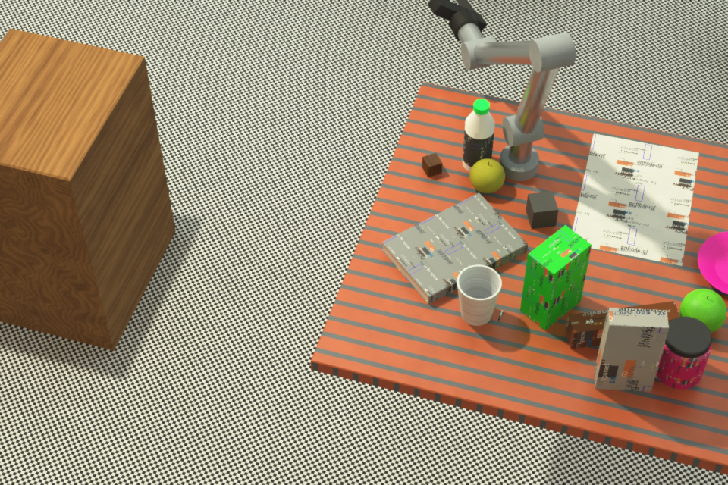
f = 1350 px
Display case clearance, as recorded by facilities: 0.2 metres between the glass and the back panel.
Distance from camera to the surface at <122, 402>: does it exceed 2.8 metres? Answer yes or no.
yes
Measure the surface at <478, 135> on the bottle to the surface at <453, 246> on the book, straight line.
In the real scene, the surface at <478, 135> on the bottle and the surface at <453, 246> on the book are separated by 0.23 metres, point to point.
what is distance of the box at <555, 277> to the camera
In camera coordinates, the box at <555, 277> has a depth of 2.28 metres.
